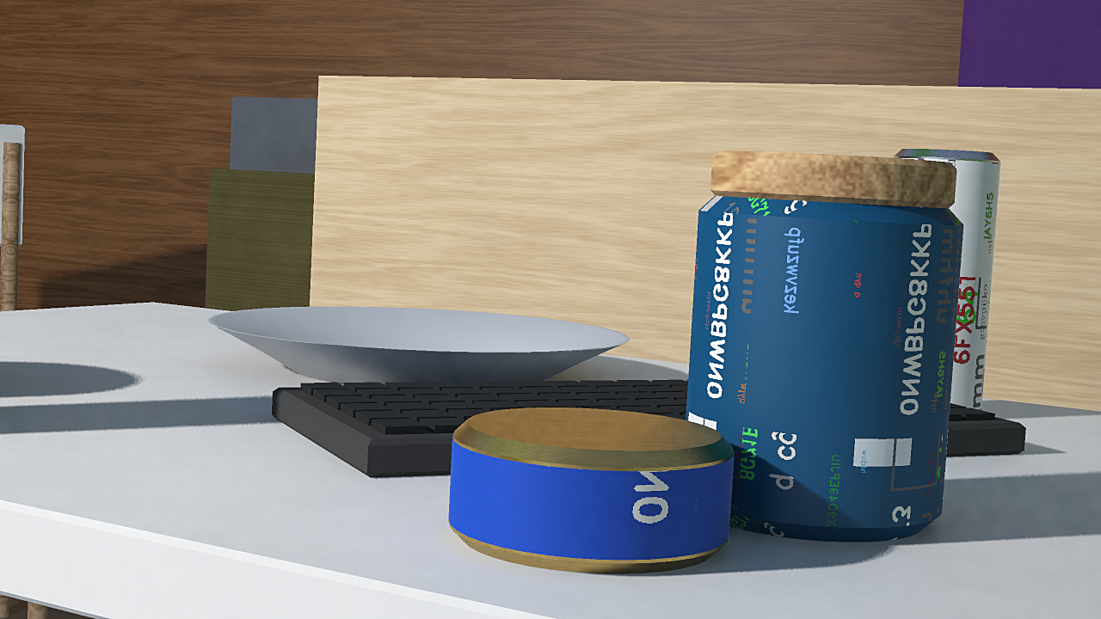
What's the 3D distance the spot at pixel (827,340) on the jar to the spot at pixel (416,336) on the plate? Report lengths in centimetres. 47.9 centimetres
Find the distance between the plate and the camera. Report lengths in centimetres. 92.3 centimetres
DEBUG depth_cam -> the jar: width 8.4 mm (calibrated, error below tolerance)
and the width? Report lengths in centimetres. 8.4 mm can't be right. It looks like about 8.4 centimetres.
